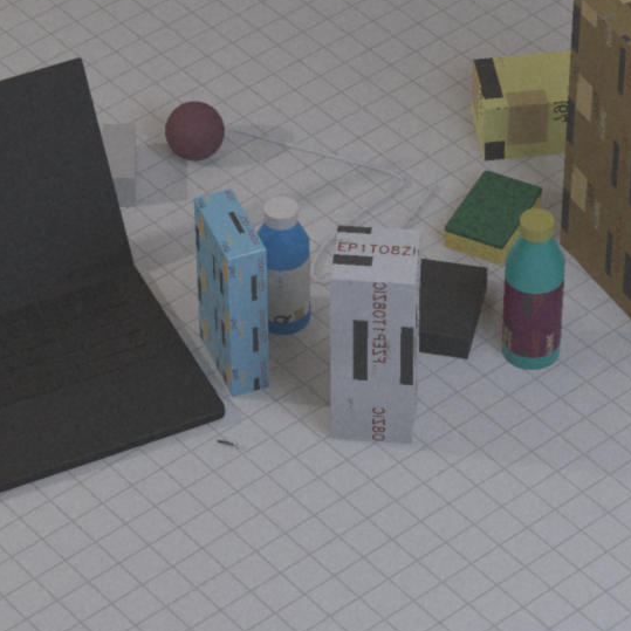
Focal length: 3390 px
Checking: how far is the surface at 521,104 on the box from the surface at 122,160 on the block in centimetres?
38
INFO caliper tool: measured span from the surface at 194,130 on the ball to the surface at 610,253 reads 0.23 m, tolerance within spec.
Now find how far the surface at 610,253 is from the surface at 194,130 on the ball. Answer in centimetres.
23
